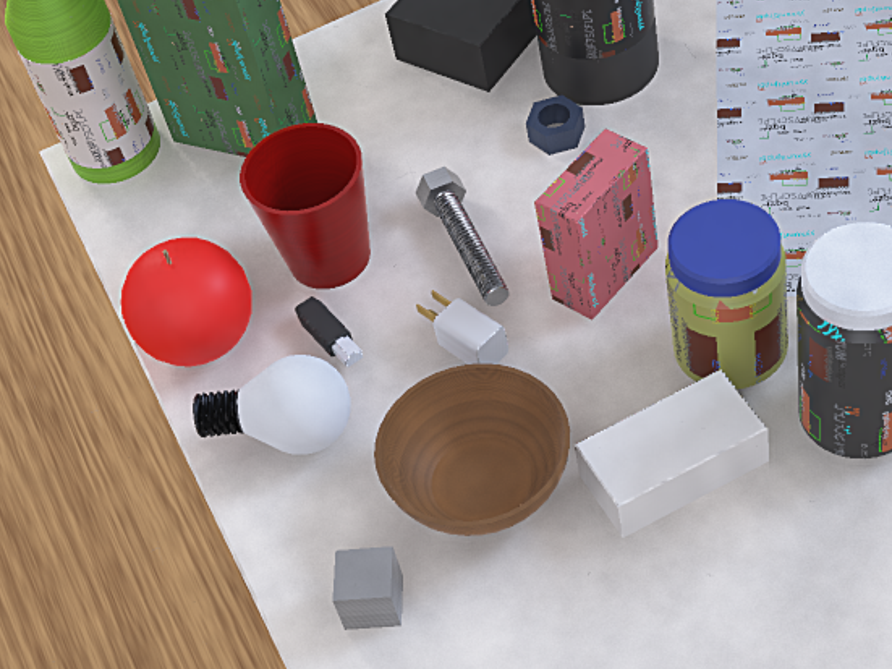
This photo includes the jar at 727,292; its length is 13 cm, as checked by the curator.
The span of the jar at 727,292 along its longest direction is 13 cm.
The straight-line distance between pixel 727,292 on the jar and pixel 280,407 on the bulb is 32.7 cm.
